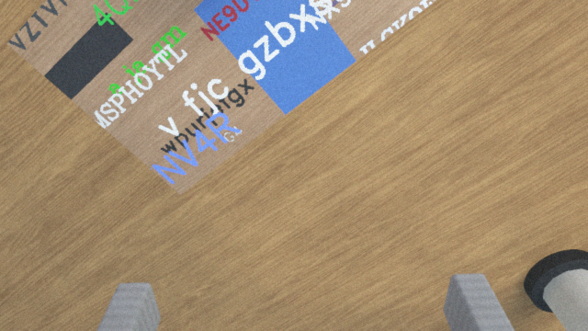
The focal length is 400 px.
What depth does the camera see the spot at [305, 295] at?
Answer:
roughly 50.7 cm
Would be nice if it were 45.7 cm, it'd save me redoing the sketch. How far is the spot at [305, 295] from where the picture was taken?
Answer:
roughly 50.7 cm
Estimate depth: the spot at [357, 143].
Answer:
roughly 40.3 cm
